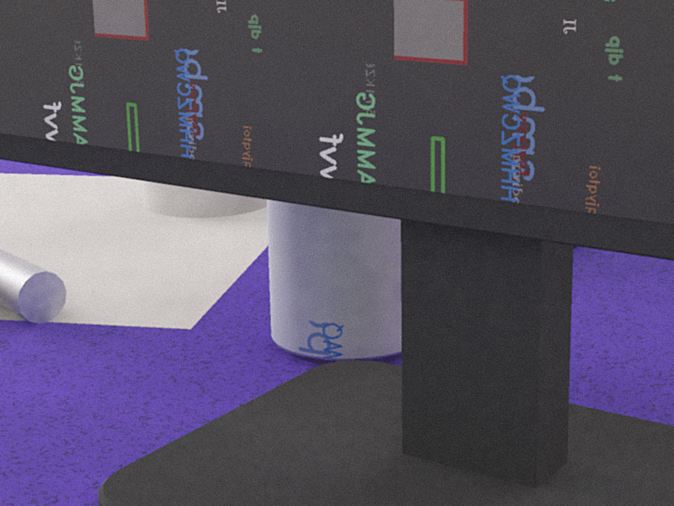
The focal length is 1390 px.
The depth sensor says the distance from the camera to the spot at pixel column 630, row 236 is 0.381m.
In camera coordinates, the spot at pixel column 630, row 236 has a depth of 0.381m.
